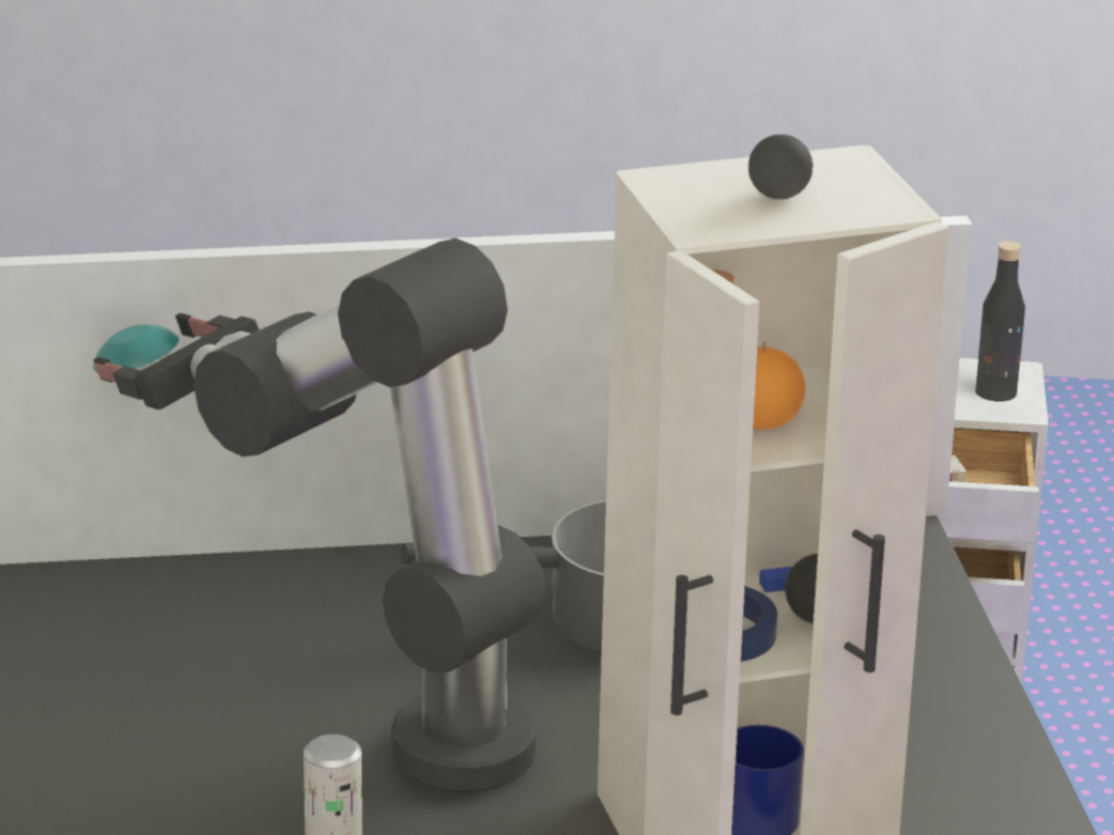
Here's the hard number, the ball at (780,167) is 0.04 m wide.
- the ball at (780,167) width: 0.04 m.
